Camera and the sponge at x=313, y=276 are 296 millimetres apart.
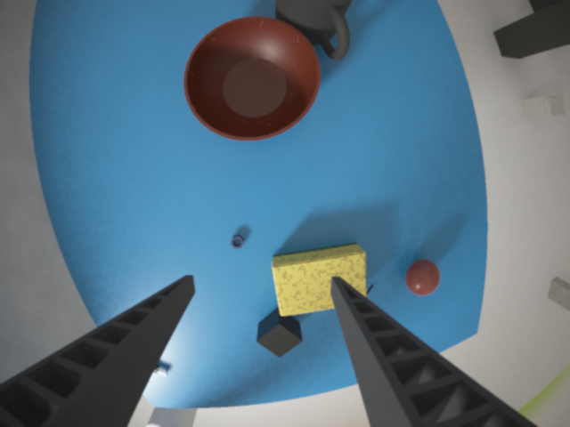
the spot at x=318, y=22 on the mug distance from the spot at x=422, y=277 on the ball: 330 millimetres
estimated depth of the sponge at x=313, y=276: 296 millimetres
